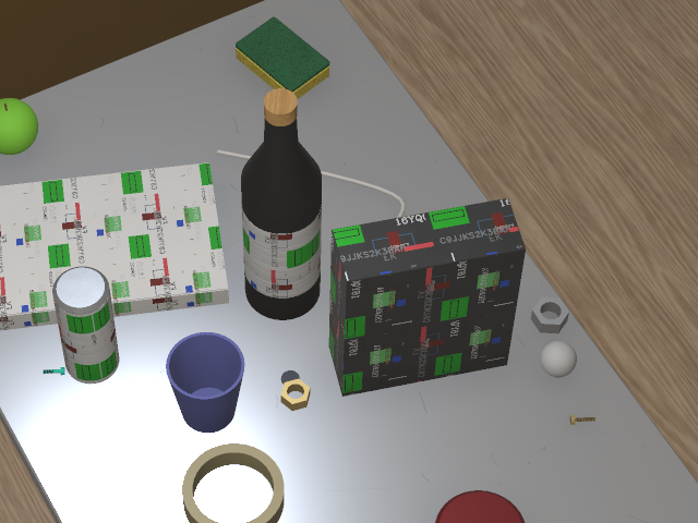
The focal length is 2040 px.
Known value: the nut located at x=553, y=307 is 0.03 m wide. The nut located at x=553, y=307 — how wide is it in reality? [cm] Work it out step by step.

Real span ≈ 3.0 cm (given)
No estimate is needed, so the answer is 3.0 cm.
